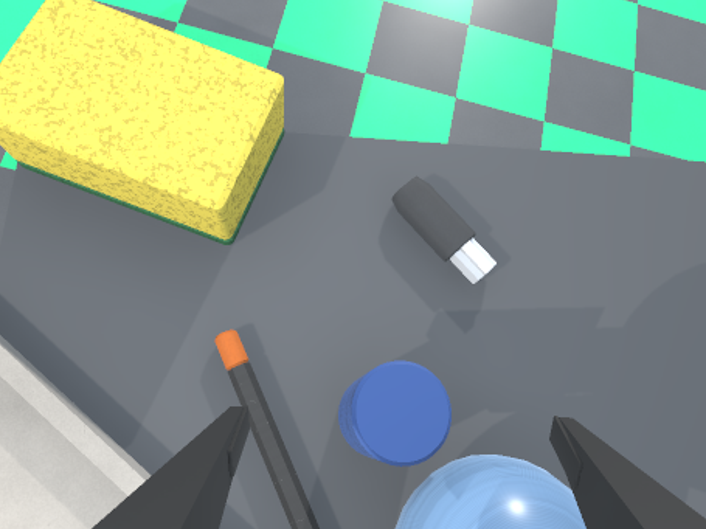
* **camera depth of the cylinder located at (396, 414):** 0.158 m
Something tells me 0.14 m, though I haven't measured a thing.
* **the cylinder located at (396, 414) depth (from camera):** 0.158 m
